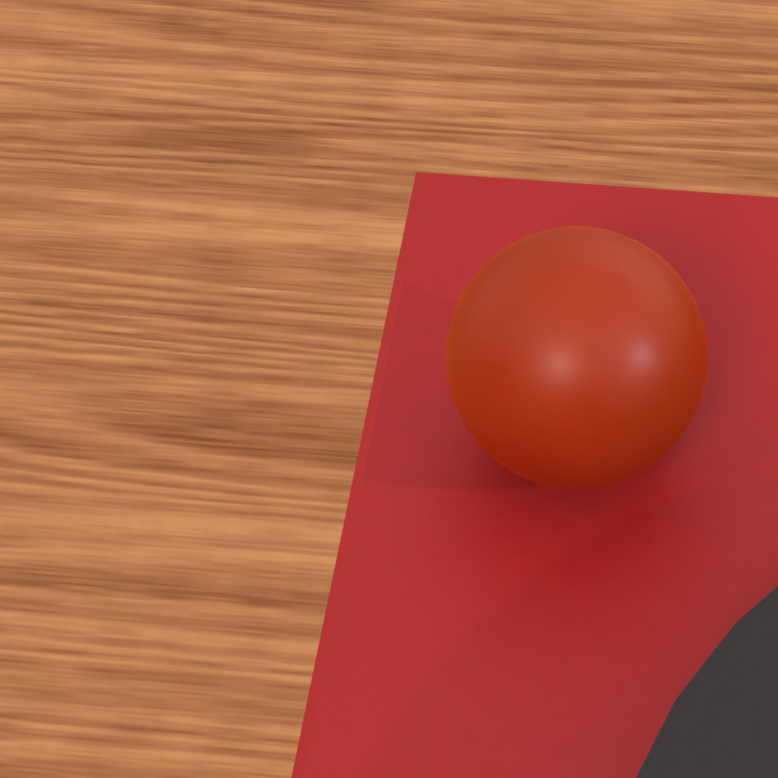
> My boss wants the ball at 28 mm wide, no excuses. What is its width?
Close to 39 mm.
